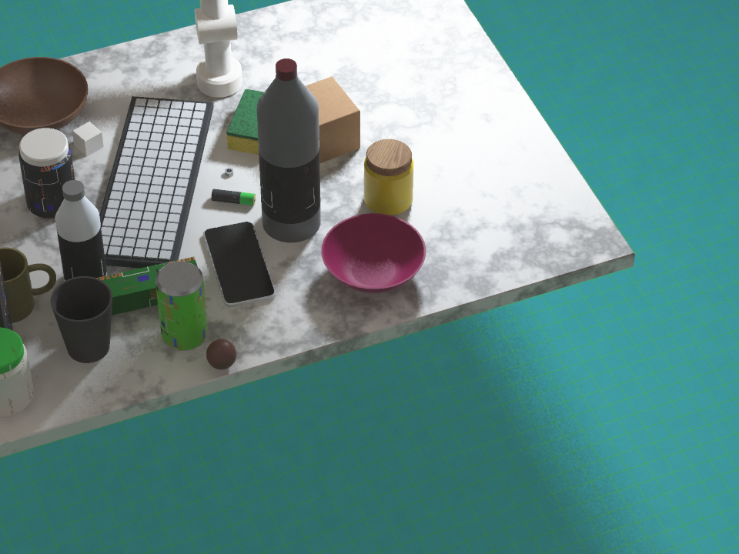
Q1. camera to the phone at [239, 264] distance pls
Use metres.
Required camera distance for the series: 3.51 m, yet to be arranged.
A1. 3.06 m.

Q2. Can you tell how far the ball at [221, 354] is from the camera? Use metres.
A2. 2.9 m.

